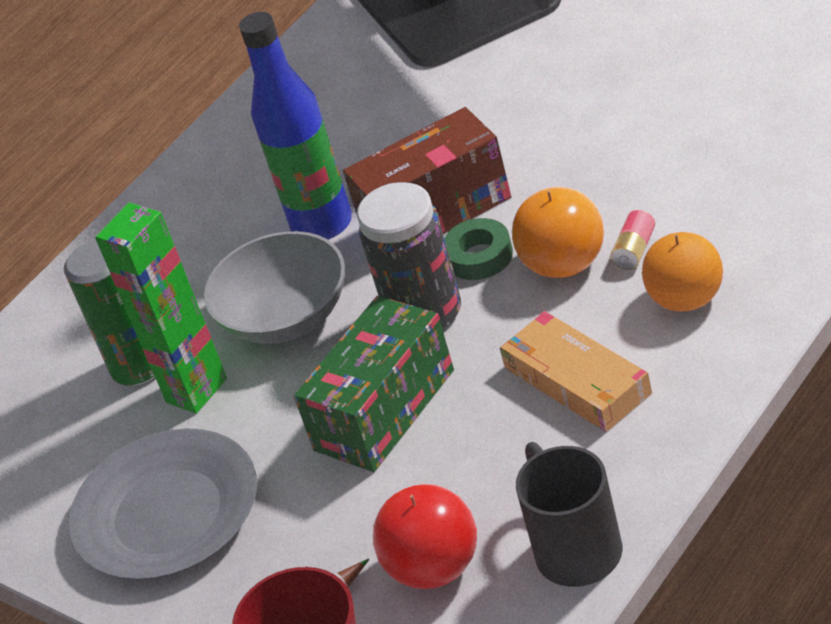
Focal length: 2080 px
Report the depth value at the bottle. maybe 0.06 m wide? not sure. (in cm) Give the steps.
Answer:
Real span ≈ 5.8 cm
Endpoints: (258, 137), (321, 116)
Span in pixels = √((321 - 258)² + (137 - 116)²) = 66 px
Distance = focal length × real span / span in pixels = 2080 × 5.8 / 66 = 182.8 cm
